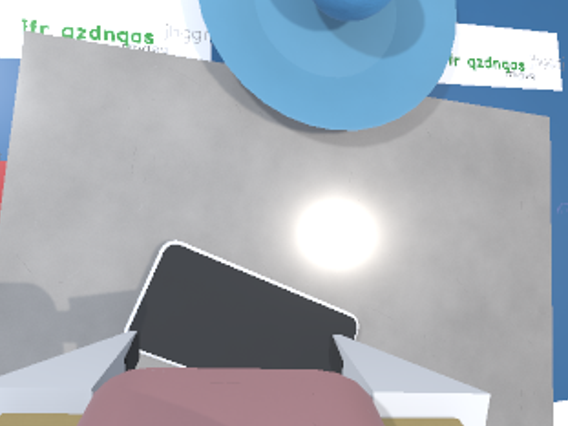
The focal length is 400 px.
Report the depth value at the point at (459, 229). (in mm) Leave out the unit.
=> 335
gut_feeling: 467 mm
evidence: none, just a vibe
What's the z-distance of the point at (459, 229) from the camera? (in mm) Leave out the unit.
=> 335
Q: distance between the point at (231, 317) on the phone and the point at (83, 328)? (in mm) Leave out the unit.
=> 92
